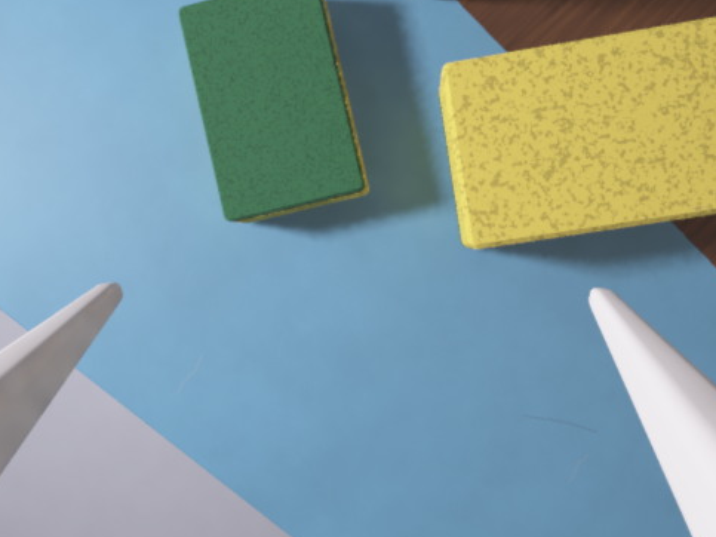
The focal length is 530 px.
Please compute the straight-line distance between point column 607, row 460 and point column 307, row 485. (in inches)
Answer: 5.5 inches
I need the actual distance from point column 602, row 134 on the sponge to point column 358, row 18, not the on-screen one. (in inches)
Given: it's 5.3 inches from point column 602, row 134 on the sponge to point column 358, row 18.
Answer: 5.3 inches
